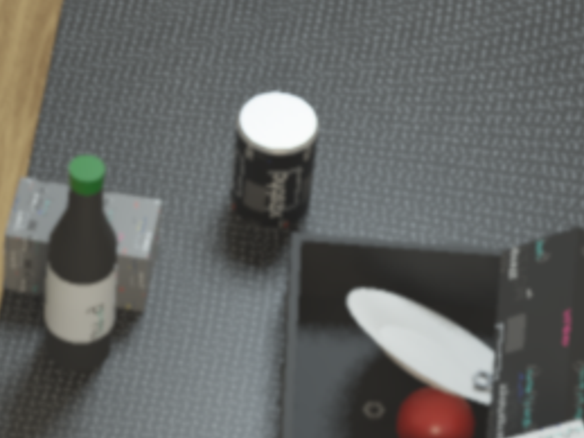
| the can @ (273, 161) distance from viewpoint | 3.5 m. |
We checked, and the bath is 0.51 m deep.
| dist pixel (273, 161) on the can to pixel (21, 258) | 0.24 m. |
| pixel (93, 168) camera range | 3.3 m. |
